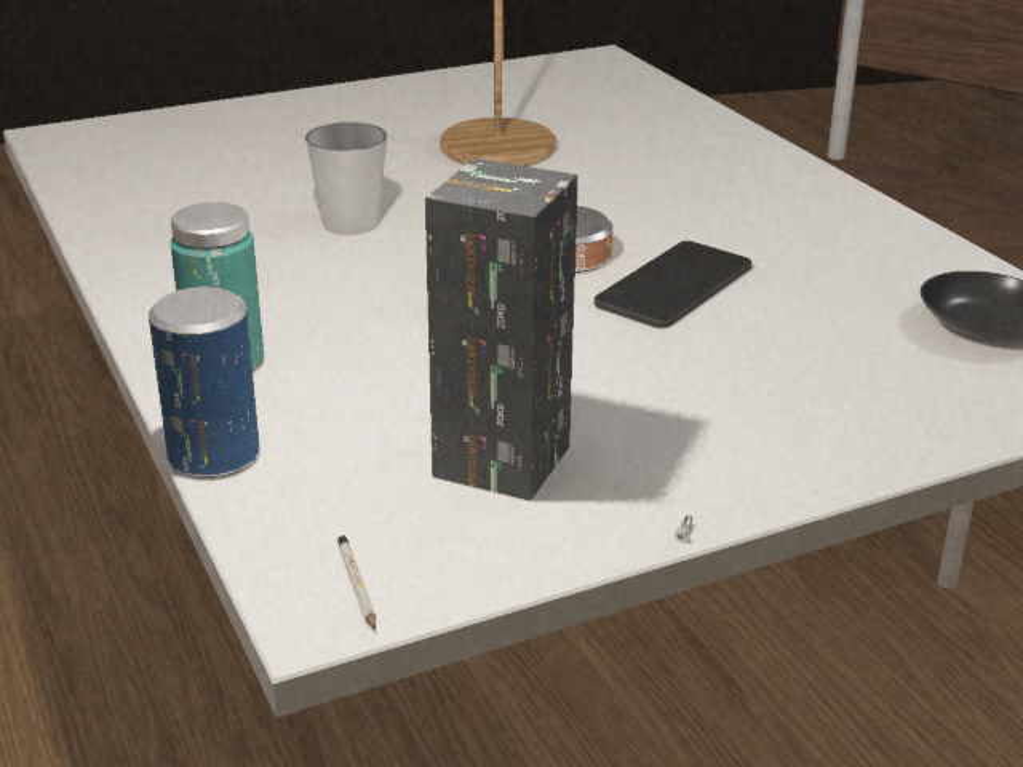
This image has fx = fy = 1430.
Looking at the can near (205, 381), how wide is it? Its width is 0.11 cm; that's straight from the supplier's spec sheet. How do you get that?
0.11 cm can't be right, so I'll go by the picture.
Depth ≈ 98.9 cm
Edges: (158, 387), (252, 377)
Size in pixels = sqrt((252 - 158)^2 + (387 - 377)^2) = 95 px
True size = depth * size in pixels / focal length = 98.9 * 95 / 1430 = 6.6 cm
